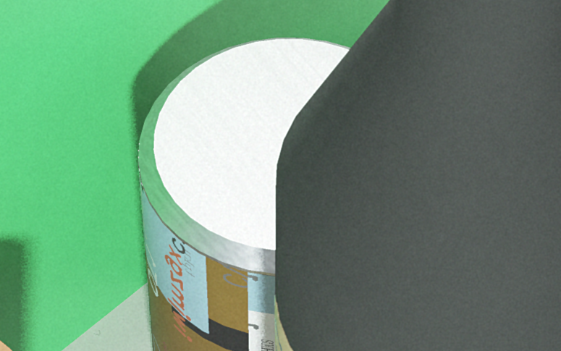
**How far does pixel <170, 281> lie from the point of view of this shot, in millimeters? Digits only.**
576

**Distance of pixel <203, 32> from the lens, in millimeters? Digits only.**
618

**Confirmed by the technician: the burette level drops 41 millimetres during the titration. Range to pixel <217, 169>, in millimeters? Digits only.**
563

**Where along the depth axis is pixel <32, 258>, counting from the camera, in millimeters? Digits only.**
620

